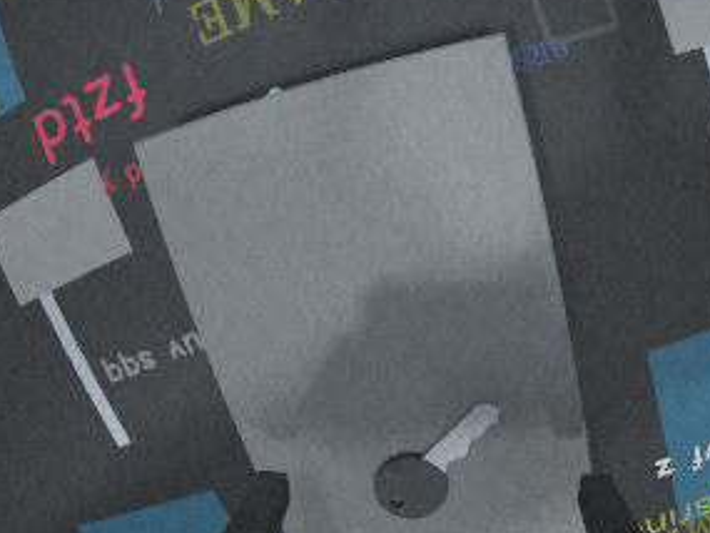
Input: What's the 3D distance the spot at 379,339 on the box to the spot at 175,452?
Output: 97mm
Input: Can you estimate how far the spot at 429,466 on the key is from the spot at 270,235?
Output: 77mm
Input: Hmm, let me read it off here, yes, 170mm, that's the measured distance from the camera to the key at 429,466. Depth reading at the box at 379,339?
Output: 165mm
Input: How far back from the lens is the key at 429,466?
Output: 170mm
